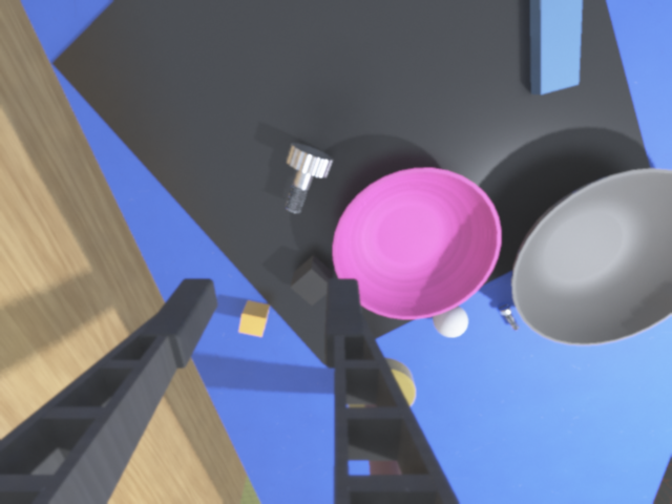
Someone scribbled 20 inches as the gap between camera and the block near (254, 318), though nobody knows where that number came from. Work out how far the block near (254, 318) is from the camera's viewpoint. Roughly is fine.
14 inches
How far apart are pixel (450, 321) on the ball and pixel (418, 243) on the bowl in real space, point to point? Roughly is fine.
4 inches
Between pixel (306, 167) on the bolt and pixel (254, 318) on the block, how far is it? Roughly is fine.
7 inches
